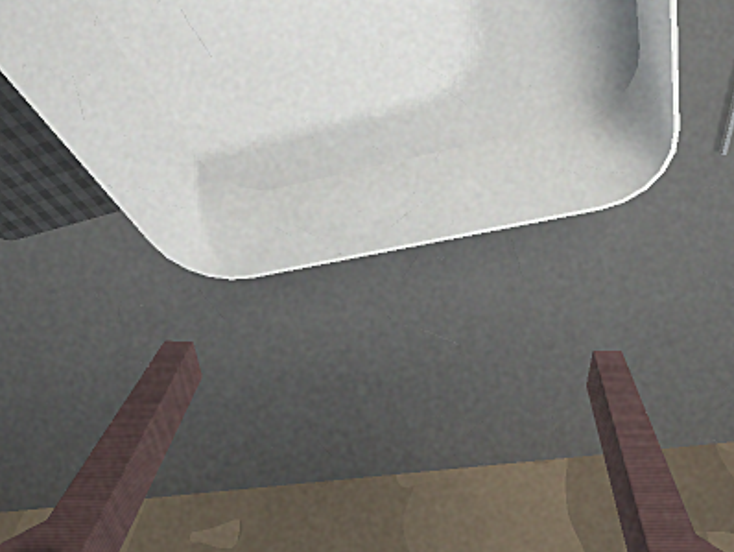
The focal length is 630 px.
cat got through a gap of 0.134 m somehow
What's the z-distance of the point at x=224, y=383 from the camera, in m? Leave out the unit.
0.612
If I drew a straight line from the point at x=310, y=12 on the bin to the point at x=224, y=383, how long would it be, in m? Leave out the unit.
0.382
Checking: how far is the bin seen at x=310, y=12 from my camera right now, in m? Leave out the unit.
0.329
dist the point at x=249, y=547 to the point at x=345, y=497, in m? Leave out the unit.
0.117
